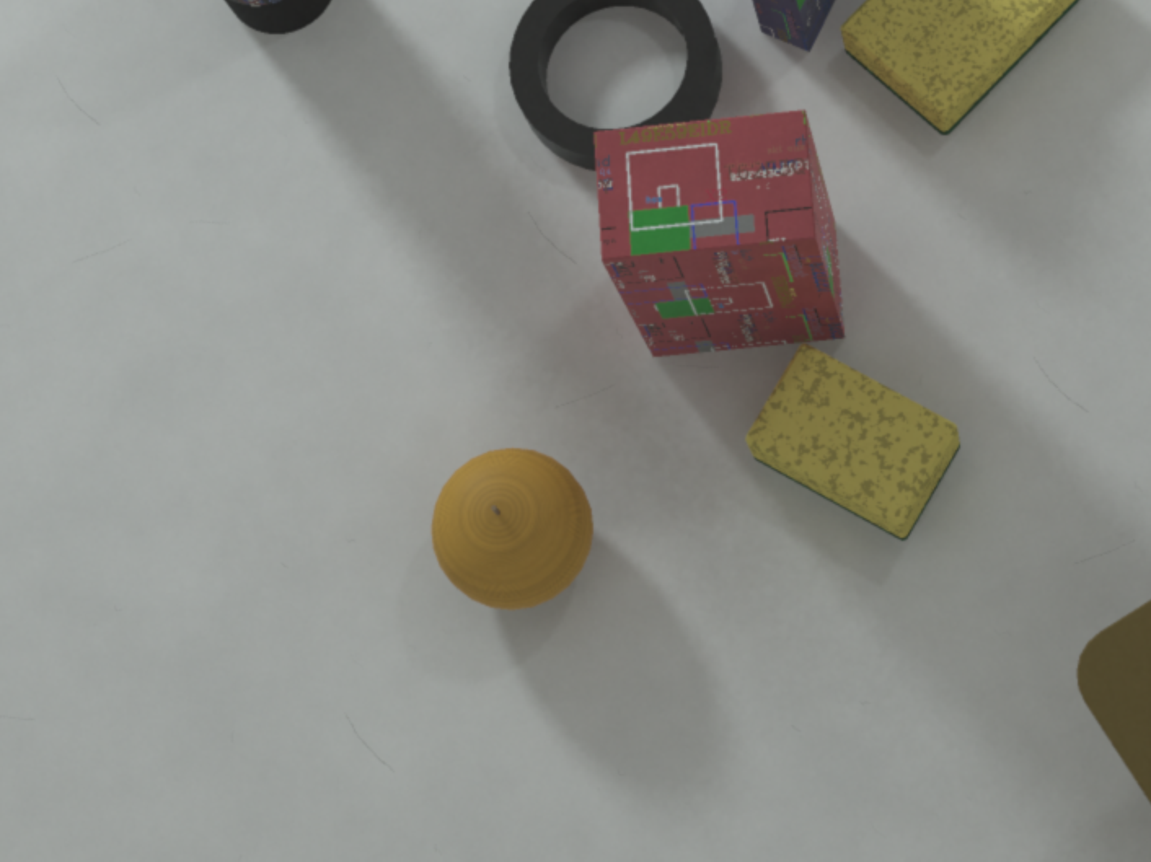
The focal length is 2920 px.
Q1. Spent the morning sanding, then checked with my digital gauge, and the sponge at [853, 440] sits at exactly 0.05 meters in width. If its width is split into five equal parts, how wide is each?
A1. 0.01 meters

